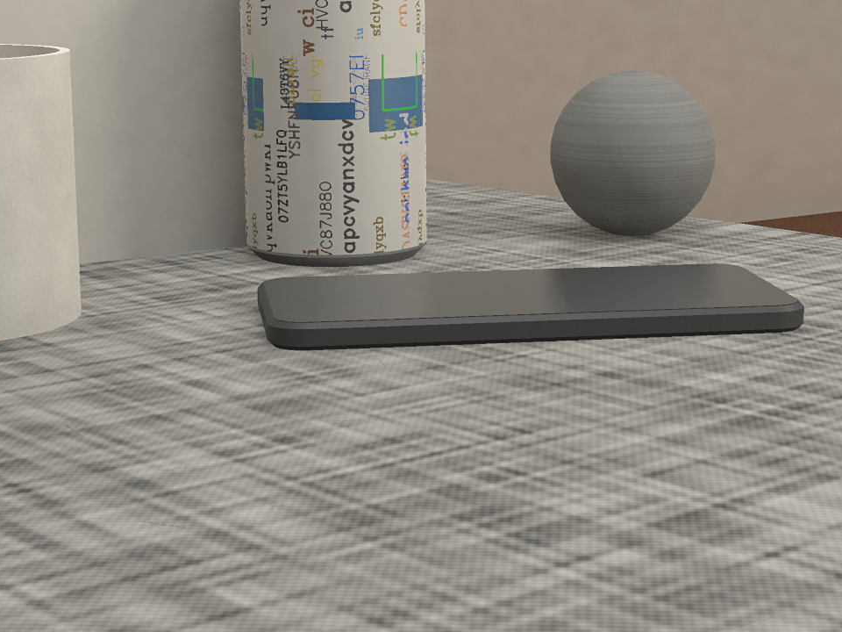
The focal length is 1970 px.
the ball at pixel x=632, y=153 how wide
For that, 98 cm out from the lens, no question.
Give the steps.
Depth = 98.0 cm (as stated)
Opposite edges: (551, 153), (715, 153)
Apparent size = 715 - 551 = 164 px
Real size = depth * apparent size / focal length = 98.0 * 164 / 1970 = 8.2 cm
